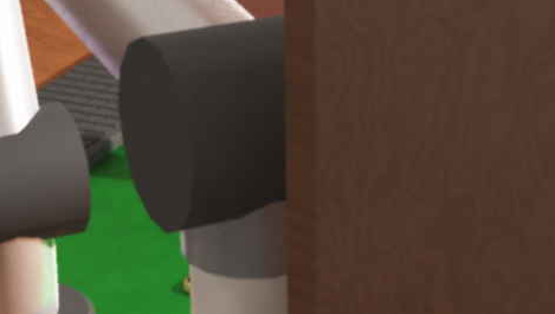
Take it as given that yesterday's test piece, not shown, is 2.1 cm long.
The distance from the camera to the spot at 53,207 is 143.7 cm.
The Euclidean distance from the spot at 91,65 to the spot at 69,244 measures 39 cm.
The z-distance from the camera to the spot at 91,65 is 205.1 cm.
